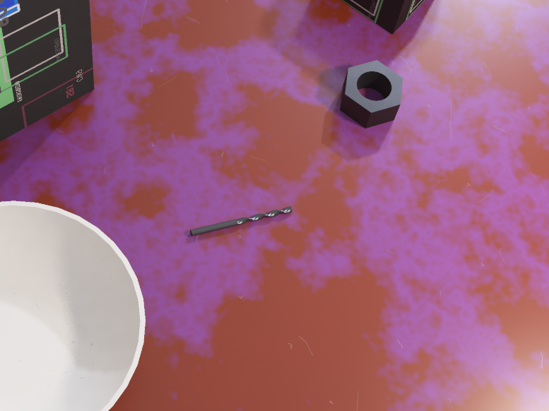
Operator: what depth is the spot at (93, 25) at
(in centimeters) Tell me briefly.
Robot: The spot at (93, 25) sits 73.6 cm from the camera.
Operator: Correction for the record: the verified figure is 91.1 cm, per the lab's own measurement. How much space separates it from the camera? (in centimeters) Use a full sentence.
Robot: Along the camera's viewing axis, the spot at (93, 25) is 91.1 cm out.
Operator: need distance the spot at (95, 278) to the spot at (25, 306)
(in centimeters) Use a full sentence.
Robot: In the real scene, the spot at (95, 278) and the spot at (25, 306) are separated by 5.6 cm, point to point.
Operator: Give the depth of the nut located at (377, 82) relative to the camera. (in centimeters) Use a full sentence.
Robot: Along the camera's viewing axis, the nut located at (377, 82) is 90.5 cm out.
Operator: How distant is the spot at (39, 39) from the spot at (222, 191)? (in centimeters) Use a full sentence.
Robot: Going straight from the spot at (222, 191) to the spot at (39, 39) covers 18.8 cm.
